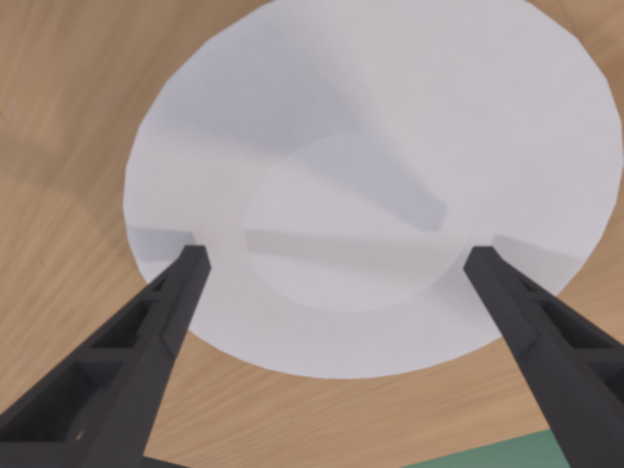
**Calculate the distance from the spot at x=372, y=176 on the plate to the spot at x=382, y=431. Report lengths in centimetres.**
It's about 23.5 cm.

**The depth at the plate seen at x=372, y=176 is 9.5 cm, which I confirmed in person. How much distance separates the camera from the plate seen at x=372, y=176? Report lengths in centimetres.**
It's 9.5 cm away.

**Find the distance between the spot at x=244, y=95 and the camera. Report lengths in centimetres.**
The depth is 7 cm.

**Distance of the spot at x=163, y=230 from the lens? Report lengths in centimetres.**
9.3 cm from the camera.

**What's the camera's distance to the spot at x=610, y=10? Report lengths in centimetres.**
7.2 cm from the camera.

